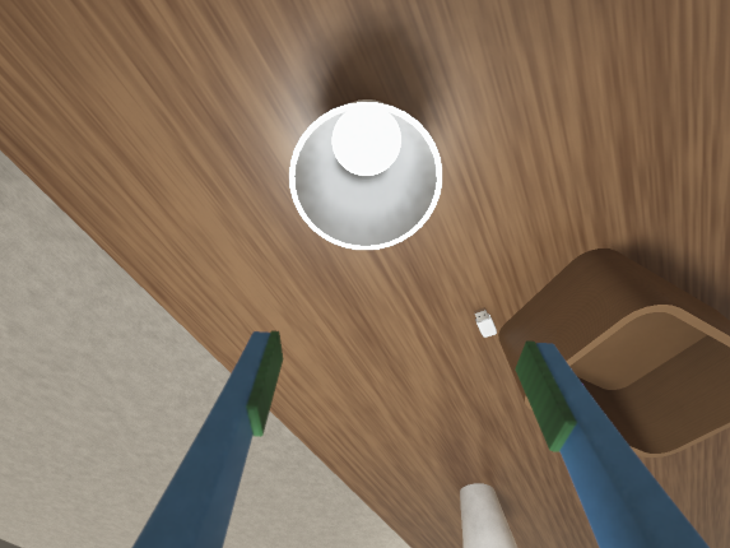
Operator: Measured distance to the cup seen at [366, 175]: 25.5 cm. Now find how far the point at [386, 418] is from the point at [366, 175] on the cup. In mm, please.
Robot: 301 mm
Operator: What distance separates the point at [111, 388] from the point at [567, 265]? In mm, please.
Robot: 1857 mm
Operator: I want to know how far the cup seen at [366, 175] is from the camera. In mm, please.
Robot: 255 mm
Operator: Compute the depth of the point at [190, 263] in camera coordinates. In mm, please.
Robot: 305 mm
